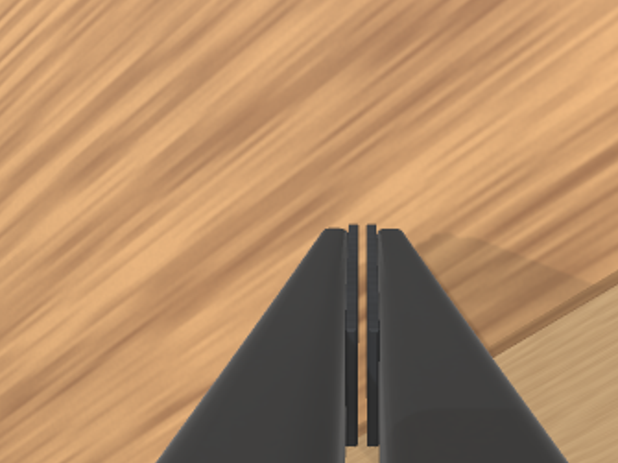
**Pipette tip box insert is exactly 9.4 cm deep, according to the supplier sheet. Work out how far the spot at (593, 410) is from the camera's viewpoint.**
approx. 95.1 cm

